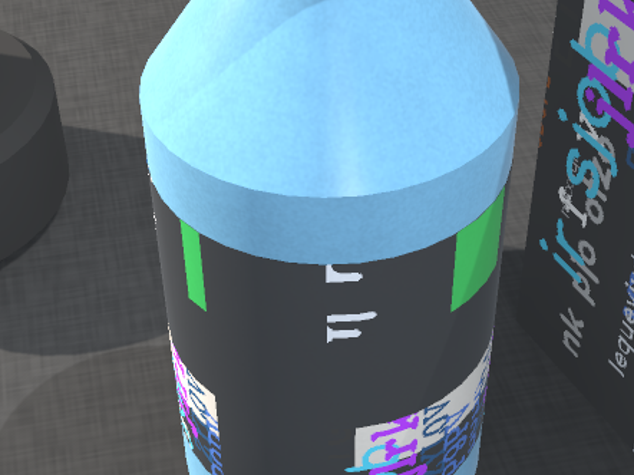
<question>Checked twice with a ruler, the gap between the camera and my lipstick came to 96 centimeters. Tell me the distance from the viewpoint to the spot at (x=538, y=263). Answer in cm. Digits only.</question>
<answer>27.7</answer>
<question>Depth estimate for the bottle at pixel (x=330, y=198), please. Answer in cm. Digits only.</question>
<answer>18.4</answer>
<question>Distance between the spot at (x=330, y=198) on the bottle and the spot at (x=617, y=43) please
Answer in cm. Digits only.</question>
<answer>7.3</answer>
